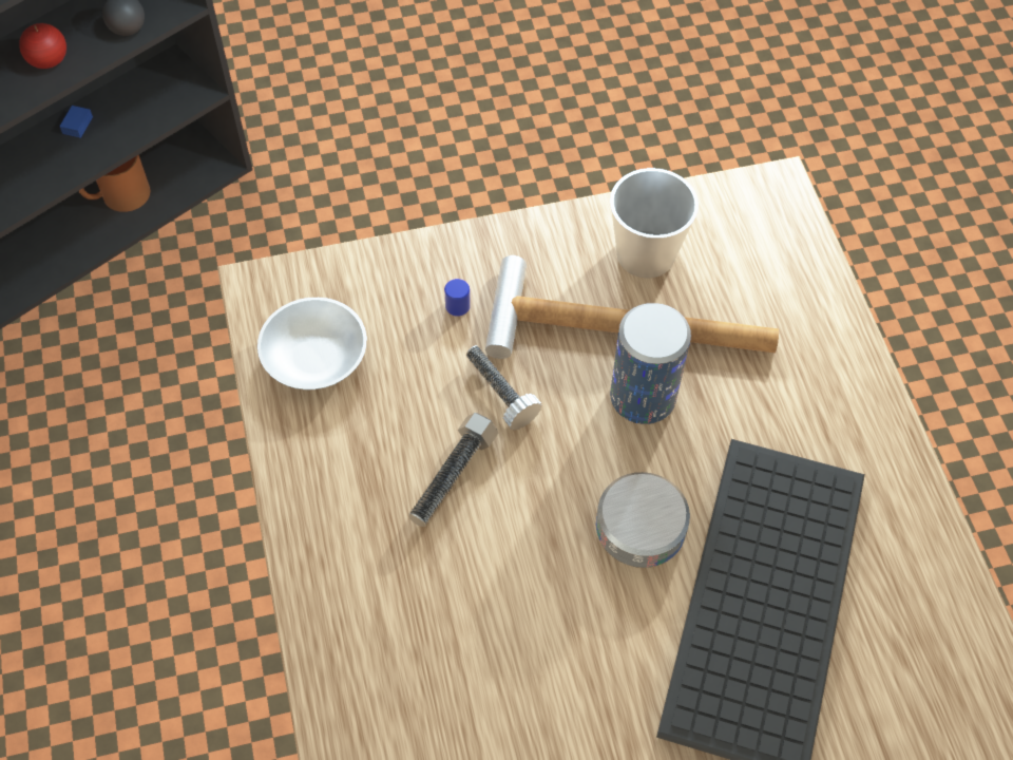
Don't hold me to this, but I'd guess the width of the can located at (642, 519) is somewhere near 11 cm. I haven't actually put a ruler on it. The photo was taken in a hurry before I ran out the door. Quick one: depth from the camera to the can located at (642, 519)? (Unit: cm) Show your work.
Physical size ≈ 8.3 cm
Opposite edges: (597, 508), (686, 530)
Size in the image = √((686 − 597)² + (530 − 508)²) = 92 px
Focal length ≈ 1350 px
Distance from the camera = focal length × physical size ÷ size in the image = 1350 × 8.3 ÷ 92 = 121.8 cm
